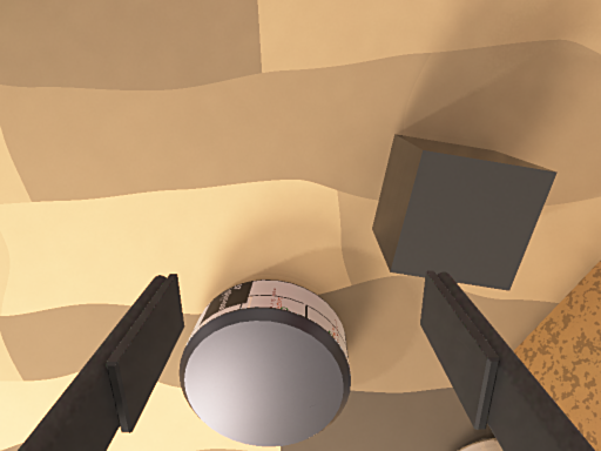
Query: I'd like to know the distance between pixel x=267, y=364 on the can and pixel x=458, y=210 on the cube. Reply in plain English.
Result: Roughly 109 mm in a straight line.
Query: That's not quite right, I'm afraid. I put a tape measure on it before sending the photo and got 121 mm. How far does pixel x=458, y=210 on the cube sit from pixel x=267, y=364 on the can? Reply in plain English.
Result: I get 121 mm.
